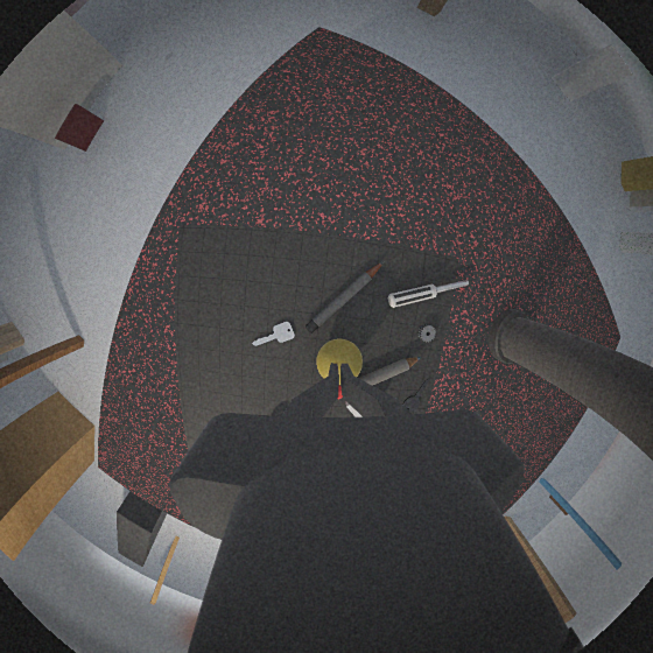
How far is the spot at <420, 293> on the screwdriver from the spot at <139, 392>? 18 in
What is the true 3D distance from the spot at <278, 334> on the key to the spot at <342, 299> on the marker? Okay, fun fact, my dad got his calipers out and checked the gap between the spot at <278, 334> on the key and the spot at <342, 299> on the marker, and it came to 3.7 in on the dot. 3.7 in
